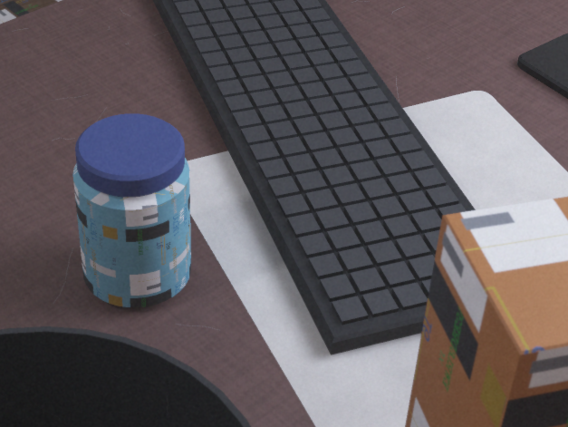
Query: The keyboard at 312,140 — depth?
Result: About 76 cm
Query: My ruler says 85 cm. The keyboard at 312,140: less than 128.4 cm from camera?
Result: Yes
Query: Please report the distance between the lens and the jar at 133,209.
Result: About 67.5 cm
